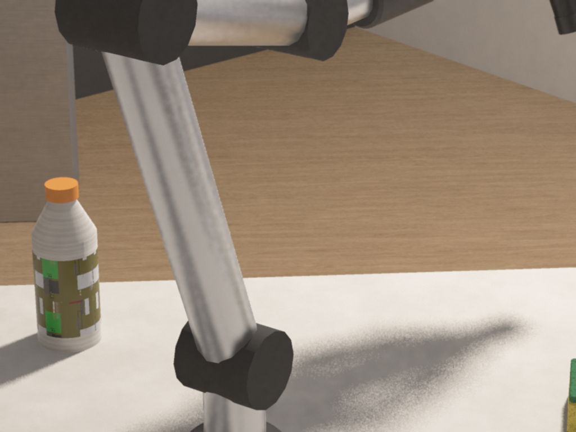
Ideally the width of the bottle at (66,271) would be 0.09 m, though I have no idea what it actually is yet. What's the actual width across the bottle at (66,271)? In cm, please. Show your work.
Distance from the camera ~ 164.2 cm
Endpoints: (33, 266), (98, 263)
Size in pixels = sqrt((98 - 33)**2 + (266 - 263)**2) = 65 px
Focal length ~ 1800 px
True size = distance from the camera * size in pixels / focal length = 164.2 * 65 / 1800 = 5.9 cm
